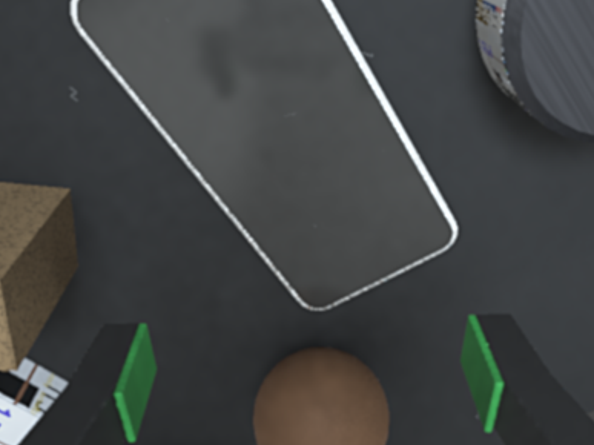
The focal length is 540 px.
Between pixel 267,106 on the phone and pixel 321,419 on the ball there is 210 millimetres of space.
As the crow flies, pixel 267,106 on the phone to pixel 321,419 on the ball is 210 millimetres.
